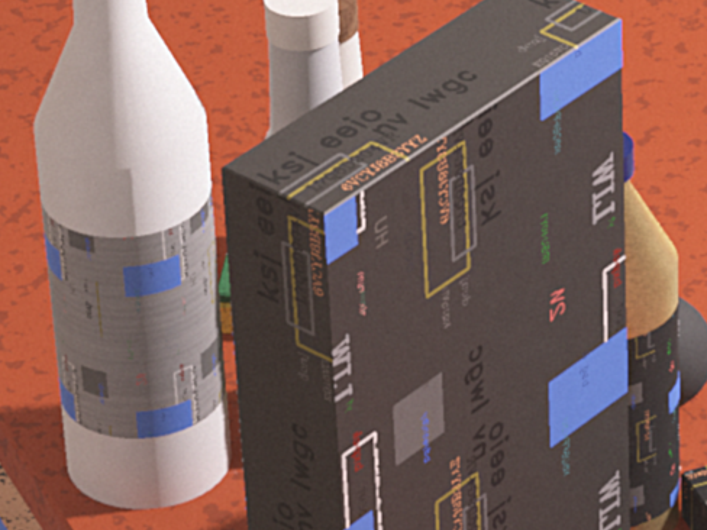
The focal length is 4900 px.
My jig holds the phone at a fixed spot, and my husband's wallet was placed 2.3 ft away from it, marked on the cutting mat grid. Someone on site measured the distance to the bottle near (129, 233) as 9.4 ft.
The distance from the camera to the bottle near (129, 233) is 9.4 ft.
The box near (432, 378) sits 8.7 ft from the camera.
